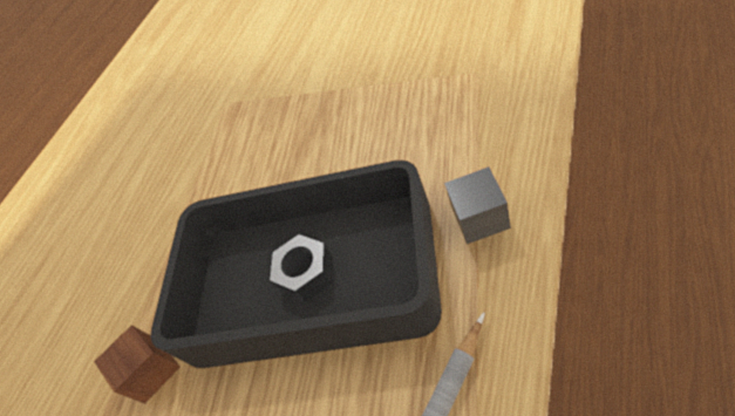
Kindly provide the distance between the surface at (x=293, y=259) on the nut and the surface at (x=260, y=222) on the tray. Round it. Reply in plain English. Around 6 cm, point to point.
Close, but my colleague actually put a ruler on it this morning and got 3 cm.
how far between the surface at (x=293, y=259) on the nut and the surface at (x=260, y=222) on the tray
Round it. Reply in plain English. It comes to 3 cm.
